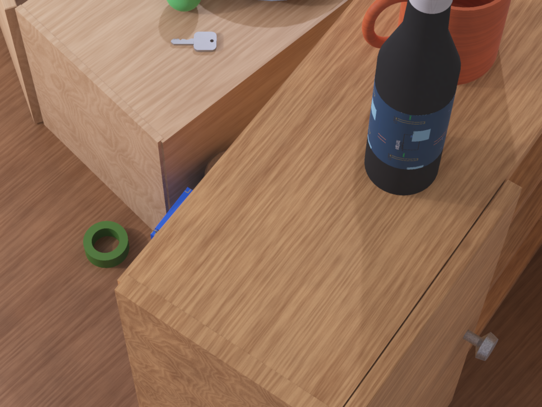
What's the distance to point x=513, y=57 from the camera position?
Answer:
45.1 inches
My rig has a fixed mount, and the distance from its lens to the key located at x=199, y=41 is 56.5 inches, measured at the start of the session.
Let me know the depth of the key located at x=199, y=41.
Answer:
56.5 inches
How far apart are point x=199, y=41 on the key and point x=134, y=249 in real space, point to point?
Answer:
10.8 inches
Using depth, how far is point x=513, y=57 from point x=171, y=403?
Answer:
16.3 inches
